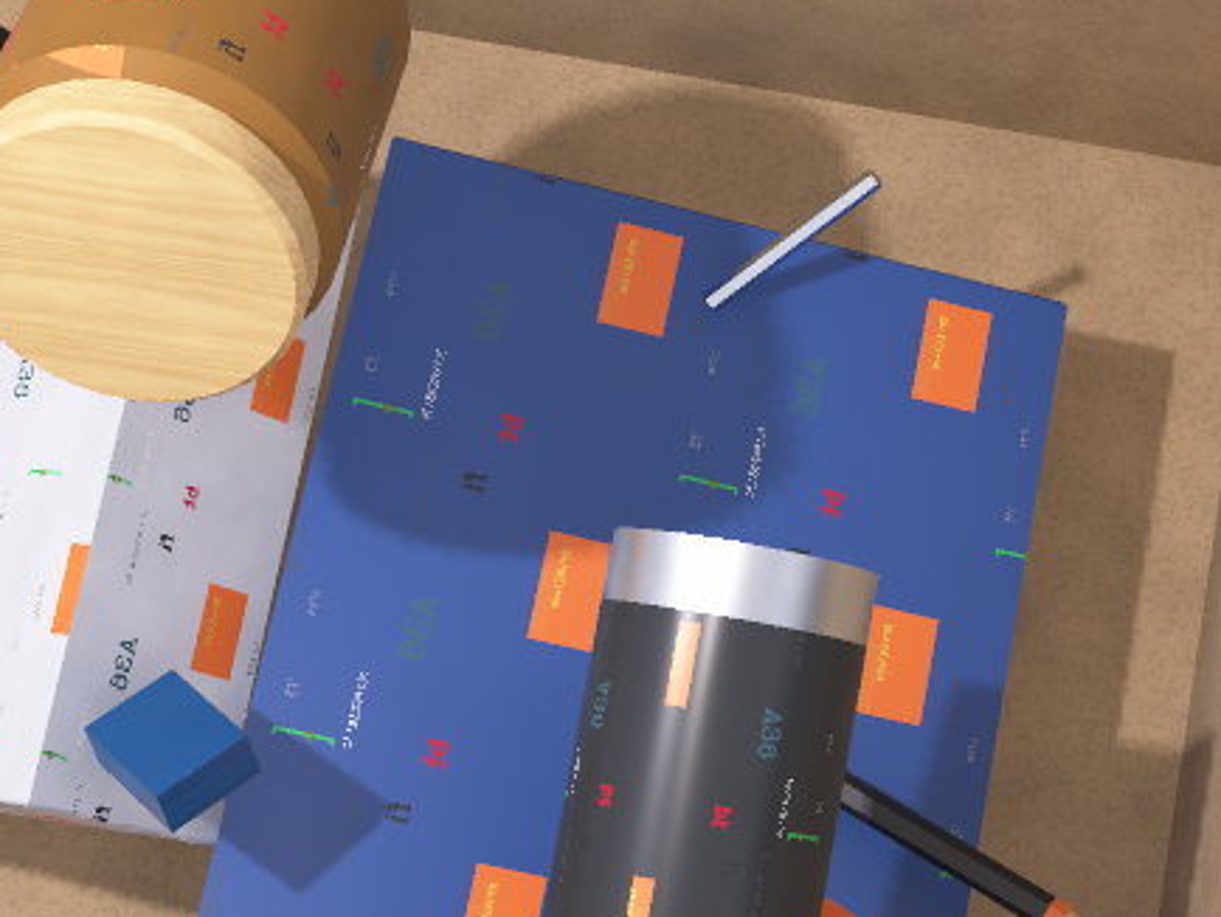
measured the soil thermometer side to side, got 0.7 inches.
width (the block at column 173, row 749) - 1 inch
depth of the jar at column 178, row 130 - 21.5 inches
